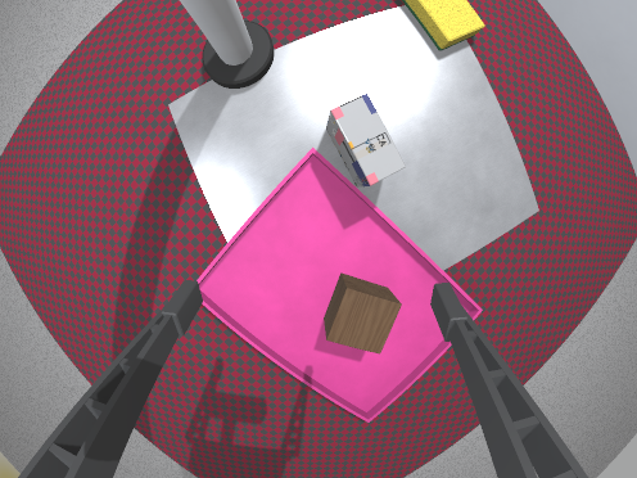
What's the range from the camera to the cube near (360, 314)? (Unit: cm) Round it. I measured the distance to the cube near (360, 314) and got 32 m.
It looks closer to 32 cm, so I'd double-check that 32 m.
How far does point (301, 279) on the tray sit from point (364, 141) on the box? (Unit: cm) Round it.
18 cm
